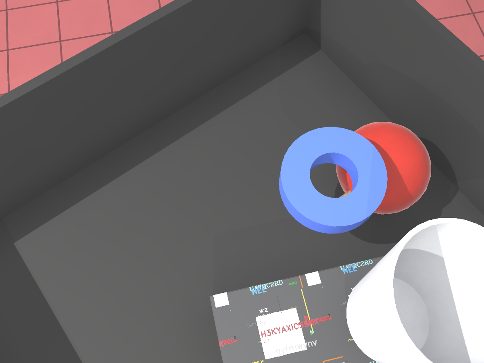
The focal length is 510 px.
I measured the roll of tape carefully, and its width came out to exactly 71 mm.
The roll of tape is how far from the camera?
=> 350 mm
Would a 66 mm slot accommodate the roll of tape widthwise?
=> No
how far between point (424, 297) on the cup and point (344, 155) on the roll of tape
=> 112 mm
